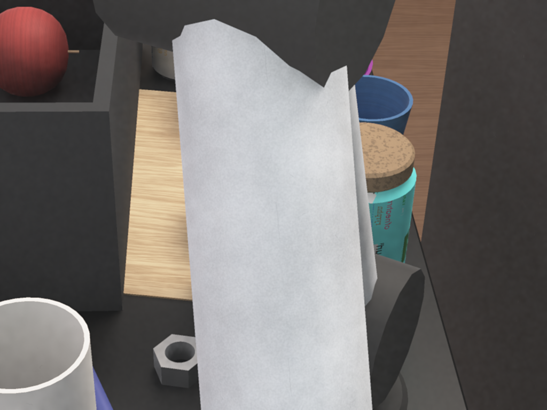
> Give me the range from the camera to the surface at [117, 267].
76.7 centimetres
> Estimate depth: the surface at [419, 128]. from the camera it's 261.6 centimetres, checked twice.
261.6 centimetres
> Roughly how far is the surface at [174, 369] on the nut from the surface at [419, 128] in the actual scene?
196.8 centimetres
